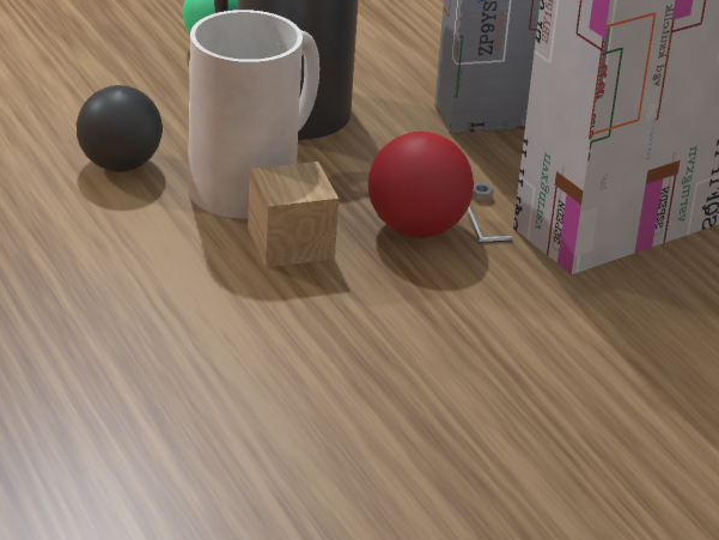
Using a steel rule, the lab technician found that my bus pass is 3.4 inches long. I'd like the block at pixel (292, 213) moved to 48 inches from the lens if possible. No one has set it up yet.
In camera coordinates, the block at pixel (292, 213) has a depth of 46.7 inches.
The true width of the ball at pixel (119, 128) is 2.2 inches.
